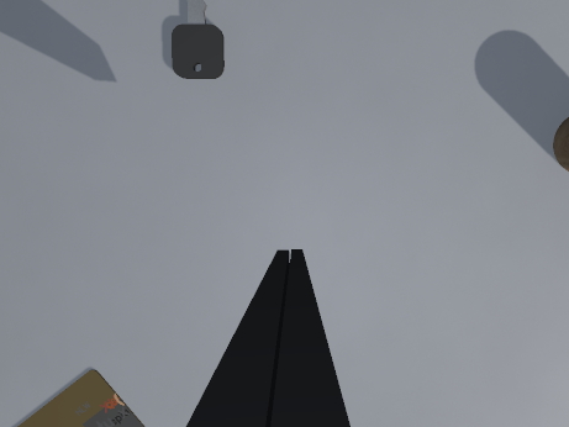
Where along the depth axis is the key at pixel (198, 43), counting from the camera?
about 19.1 centimeters

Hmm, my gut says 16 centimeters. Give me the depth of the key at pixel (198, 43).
about 19.1 centimeters

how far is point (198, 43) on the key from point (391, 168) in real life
about 10.3 centimeters

